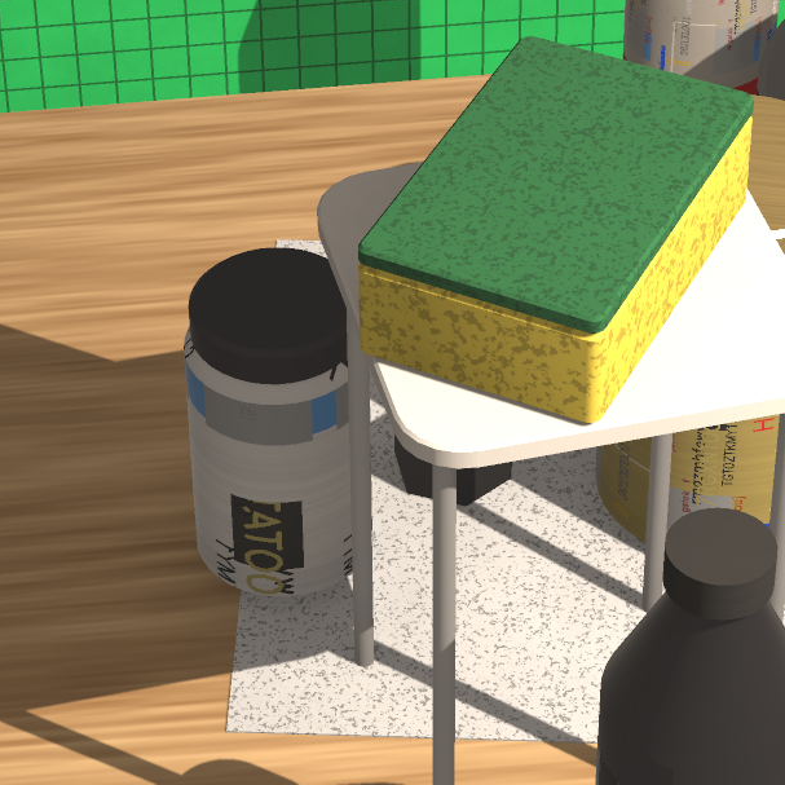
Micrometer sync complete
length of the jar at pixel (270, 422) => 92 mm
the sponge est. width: 61 mm
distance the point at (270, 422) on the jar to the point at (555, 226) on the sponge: 147 mm
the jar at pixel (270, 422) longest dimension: 92 mm
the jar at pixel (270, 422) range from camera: 805 mm
